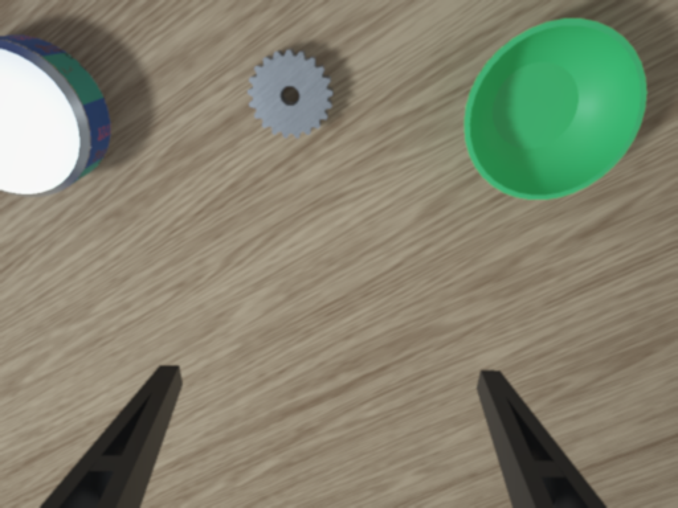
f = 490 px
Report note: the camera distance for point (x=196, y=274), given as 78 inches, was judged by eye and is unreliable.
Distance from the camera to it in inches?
approximately 13.4 inches
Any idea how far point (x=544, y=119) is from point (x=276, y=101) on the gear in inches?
approximately 6.2 inches
